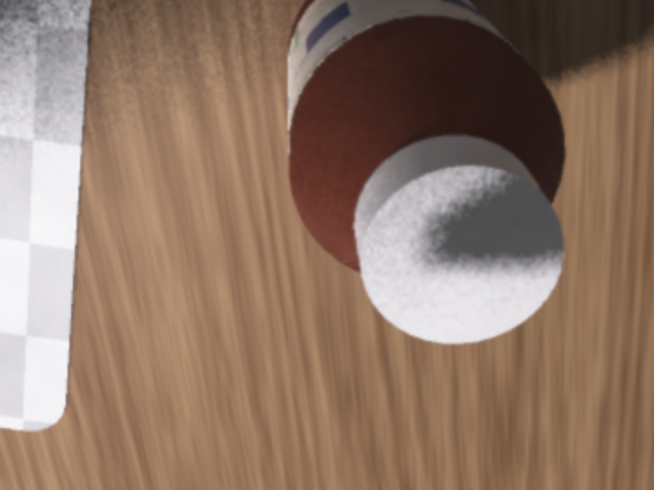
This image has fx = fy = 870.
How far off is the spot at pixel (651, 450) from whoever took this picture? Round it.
Its depth is about 31 cm.

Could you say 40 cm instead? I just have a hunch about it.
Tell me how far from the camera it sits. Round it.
31 cm from the camera.

